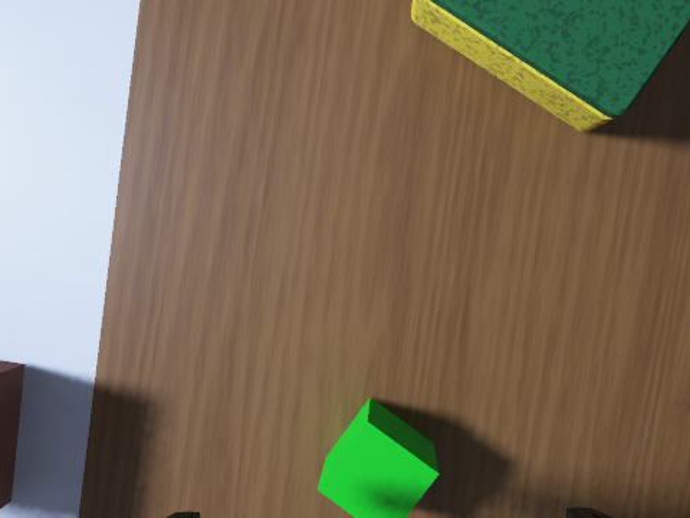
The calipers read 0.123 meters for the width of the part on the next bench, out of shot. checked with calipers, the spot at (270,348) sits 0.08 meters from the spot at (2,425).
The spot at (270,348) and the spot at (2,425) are 0.08 meters apart.
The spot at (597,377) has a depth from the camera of 0.166 meters.
